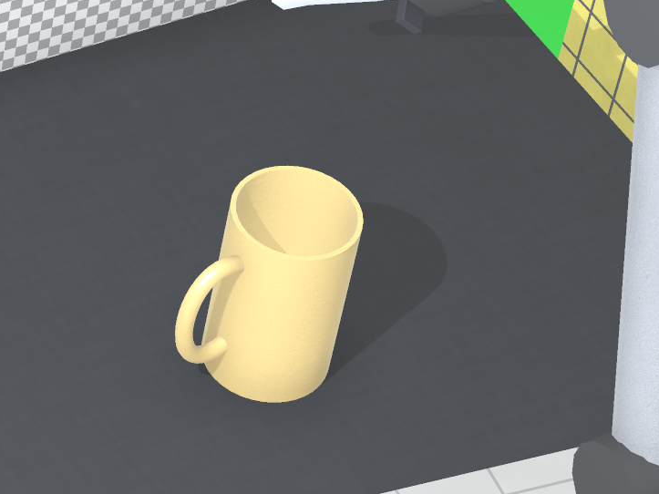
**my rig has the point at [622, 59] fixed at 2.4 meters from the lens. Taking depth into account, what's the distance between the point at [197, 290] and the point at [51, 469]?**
Approximately 0.12 meters.

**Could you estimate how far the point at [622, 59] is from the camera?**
2.4 meters.

